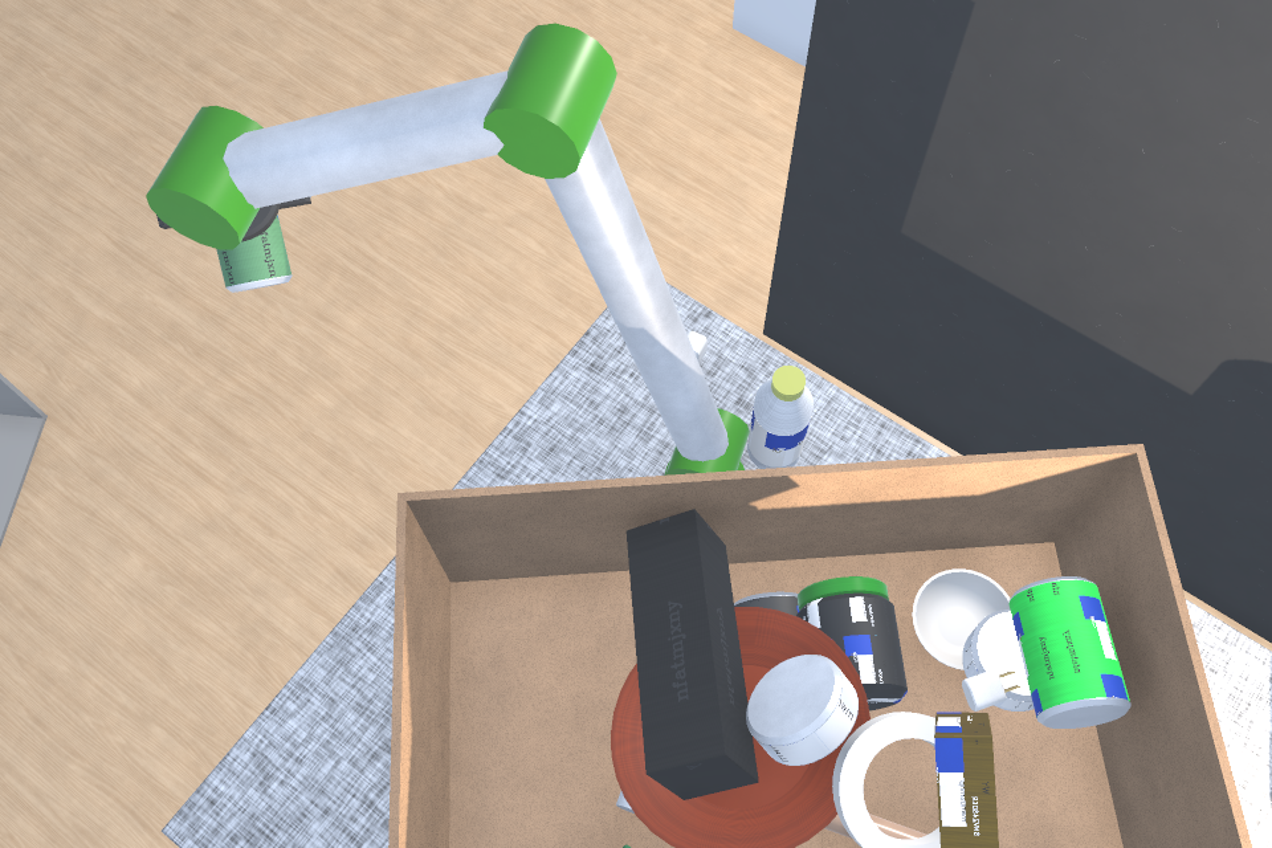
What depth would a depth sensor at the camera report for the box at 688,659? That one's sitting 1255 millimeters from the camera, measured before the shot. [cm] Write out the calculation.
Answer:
Distance from the camera ≈ 125.5 cm (from the question)
No estimate is needed, so the answer is 125.5 cm.
